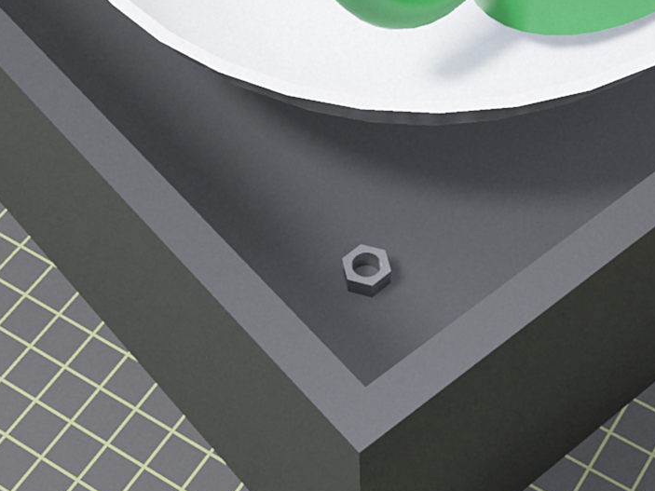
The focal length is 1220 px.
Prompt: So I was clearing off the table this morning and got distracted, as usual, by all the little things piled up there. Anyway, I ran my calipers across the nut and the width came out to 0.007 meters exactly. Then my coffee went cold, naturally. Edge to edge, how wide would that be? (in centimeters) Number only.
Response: 0.7

